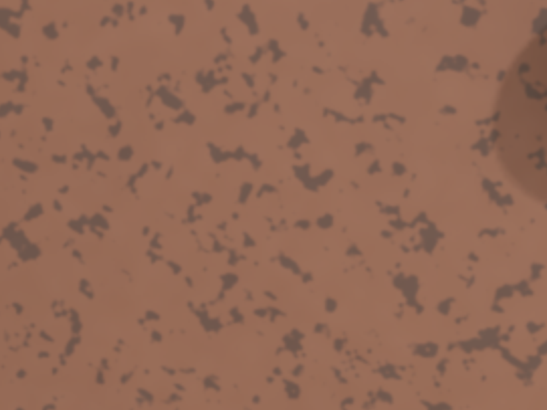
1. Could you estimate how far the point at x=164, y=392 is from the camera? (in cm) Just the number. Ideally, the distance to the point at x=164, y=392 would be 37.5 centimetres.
27.8
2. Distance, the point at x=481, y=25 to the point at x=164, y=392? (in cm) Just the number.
11
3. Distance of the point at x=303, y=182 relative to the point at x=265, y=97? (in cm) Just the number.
1.9
